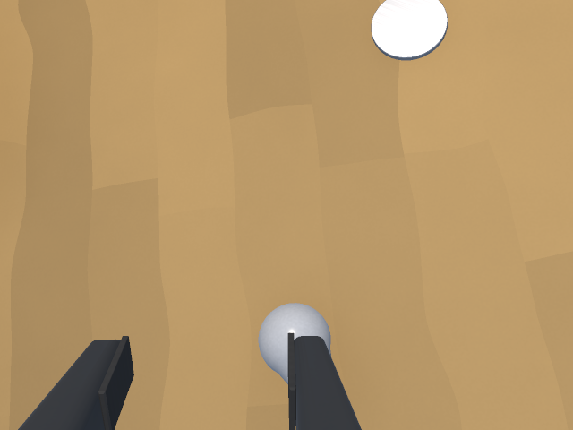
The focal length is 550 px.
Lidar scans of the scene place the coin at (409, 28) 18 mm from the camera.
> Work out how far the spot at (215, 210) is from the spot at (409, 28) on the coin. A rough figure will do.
Approximately 9 cm
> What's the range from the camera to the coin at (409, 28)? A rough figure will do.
Roughly 18 cm. The 18 mm figure must have the wrong number or unit.
